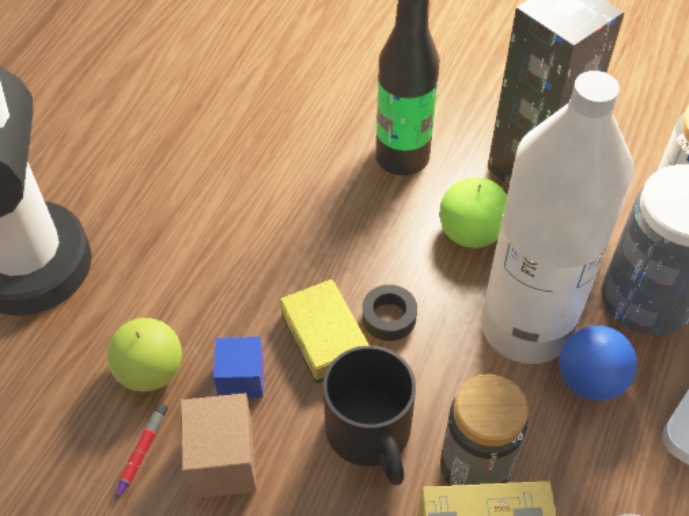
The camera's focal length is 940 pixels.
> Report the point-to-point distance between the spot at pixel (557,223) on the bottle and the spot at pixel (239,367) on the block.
12.1 inches or so.
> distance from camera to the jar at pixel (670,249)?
Looks like 31.1 inches.
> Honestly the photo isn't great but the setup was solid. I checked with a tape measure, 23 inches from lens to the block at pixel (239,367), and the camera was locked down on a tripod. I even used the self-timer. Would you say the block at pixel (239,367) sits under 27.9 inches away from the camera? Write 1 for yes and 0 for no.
1
